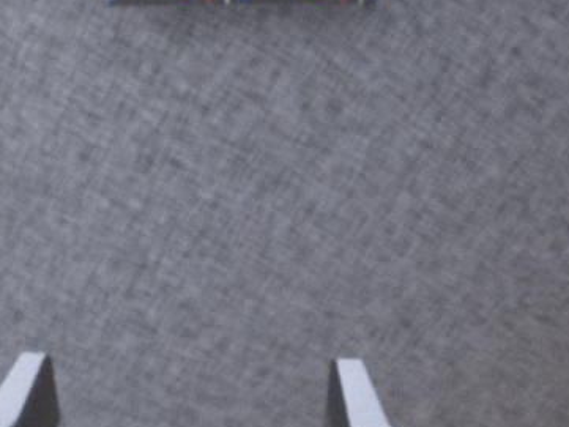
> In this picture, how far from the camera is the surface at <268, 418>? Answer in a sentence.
The camera sees the surface at <268, 418> at a depth of 55.5 cm.
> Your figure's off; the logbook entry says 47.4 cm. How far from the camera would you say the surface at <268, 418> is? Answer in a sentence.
Seen from the camera, the surface at <268, 418> lies at a depth of 47.4 cm.
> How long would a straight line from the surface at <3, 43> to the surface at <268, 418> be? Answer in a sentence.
A straight line from the surface at <3, 43> to the surface at <268, 418> would be 30.6 cm long.
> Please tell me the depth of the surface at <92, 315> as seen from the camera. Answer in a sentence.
The depth at the surface at <92, 315> is 43.2 cm.
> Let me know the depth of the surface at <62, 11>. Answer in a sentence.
The camera sees the surface at <62, 11> at a depth of 35.7 cm.
